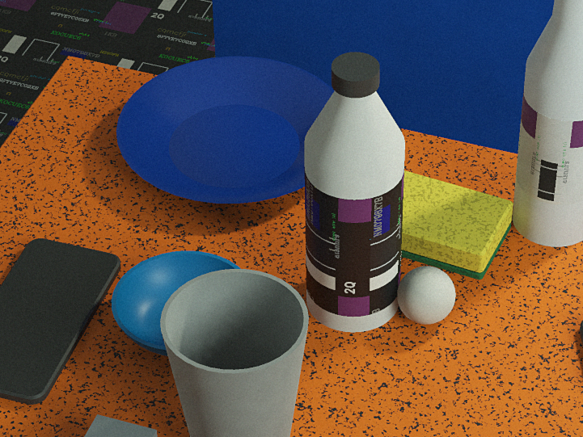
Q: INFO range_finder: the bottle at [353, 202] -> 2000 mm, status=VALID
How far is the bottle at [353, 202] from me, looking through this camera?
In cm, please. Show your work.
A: Depth = 200.0 cm (given)
No estimate is needed, so the answer is 200.0 cm.
